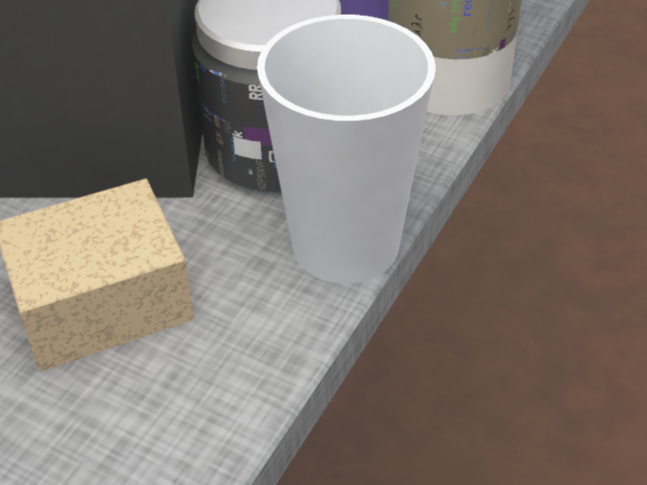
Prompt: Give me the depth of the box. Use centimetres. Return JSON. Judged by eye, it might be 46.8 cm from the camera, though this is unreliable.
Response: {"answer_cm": 46}

